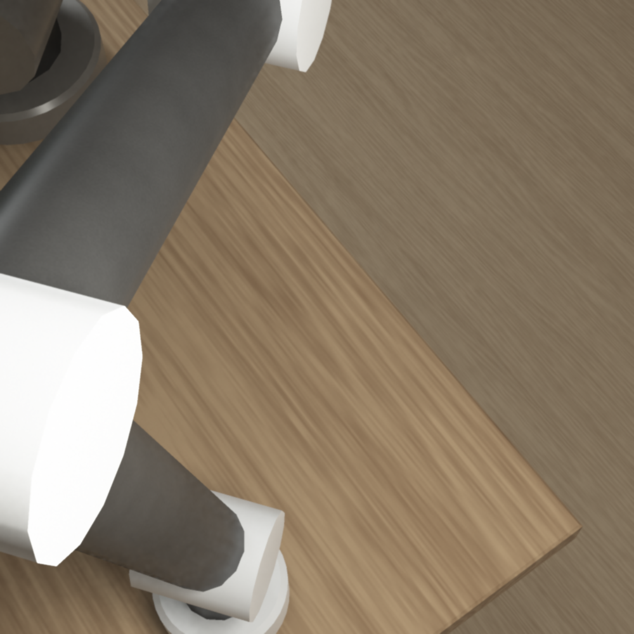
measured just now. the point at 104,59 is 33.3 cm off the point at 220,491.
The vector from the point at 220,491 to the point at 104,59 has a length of 33.3 cm.
